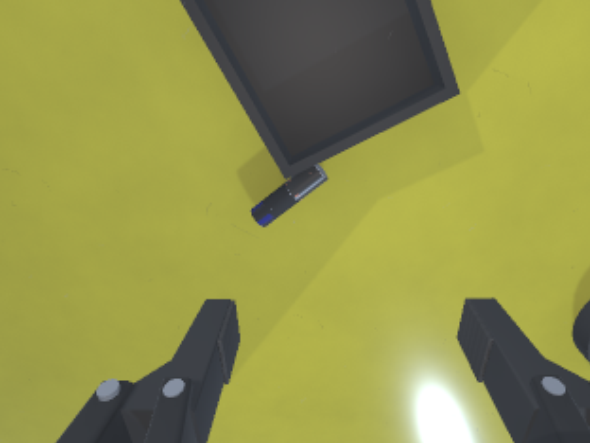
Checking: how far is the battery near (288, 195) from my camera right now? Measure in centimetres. 20.3 cm
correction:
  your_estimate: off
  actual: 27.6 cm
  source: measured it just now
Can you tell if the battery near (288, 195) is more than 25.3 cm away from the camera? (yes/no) yes
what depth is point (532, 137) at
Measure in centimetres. 26 cm
